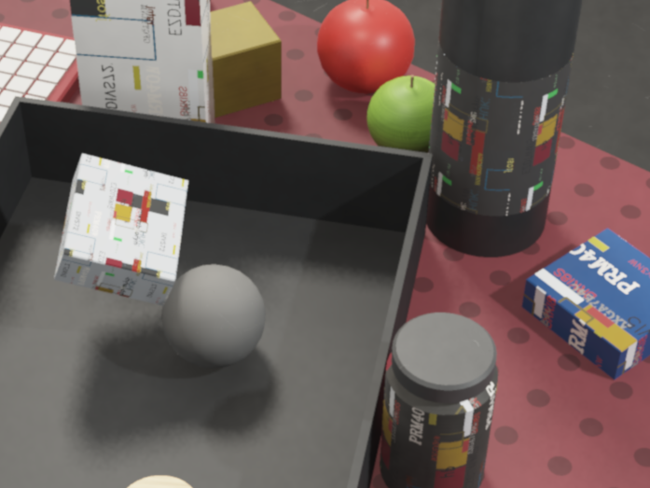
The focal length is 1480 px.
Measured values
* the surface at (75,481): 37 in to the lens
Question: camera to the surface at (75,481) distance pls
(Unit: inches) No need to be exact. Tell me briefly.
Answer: 37 in.

